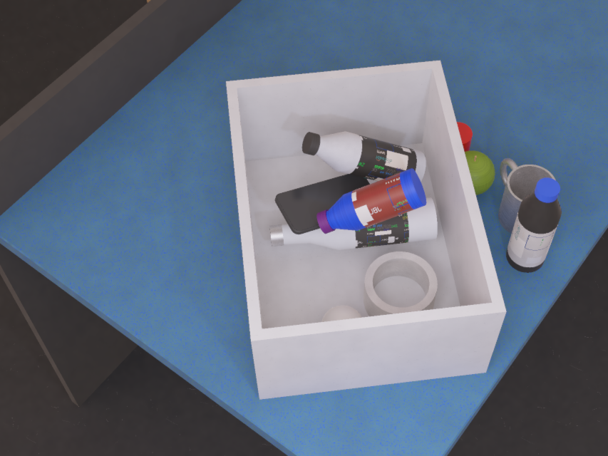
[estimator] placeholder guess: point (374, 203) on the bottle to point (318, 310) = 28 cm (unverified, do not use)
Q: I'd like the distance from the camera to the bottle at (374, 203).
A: It's roughly 122 cm from the lens.
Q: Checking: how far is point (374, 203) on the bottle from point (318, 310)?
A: It comes to 18 cm.
